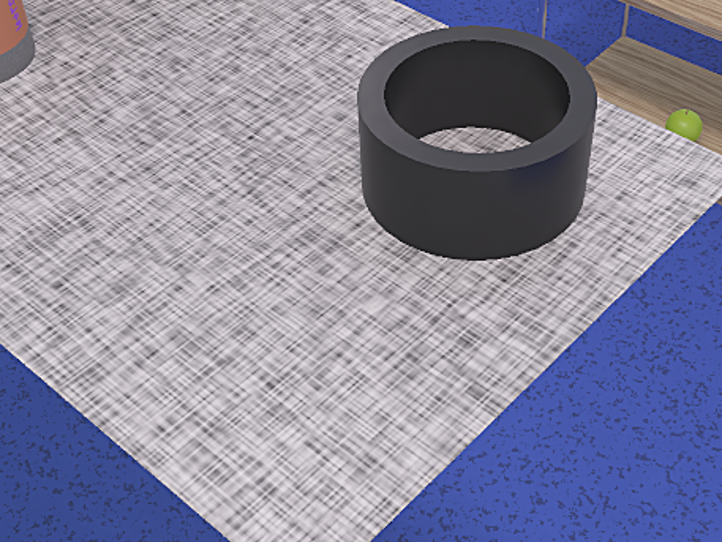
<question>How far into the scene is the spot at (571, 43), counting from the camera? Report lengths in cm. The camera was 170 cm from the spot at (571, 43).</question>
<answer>170 cm</answer>
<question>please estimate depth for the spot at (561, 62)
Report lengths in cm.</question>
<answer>about 36.8 cm</answer>
